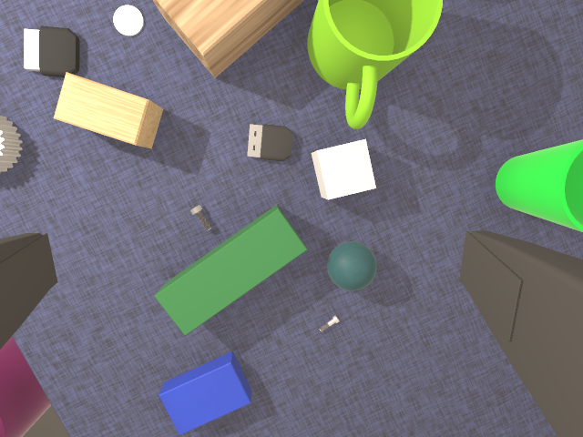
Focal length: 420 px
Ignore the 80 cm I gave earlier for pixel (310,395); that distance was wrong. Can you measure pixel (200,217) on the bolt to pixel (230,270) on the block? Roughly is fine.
approximately 6 cm
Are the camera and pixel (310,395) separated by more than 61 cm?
no
